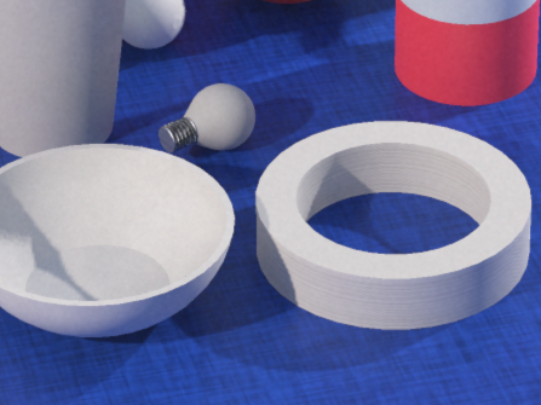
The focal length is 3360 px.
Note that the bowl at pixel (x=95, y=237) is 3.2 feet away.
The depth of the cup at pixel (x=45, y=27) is 3.2 feet.
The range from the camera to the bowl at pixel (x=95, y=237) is 3.2 feet.
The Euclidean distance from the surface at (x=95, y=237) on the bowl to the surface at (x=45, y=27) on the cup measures 0.2 feet.
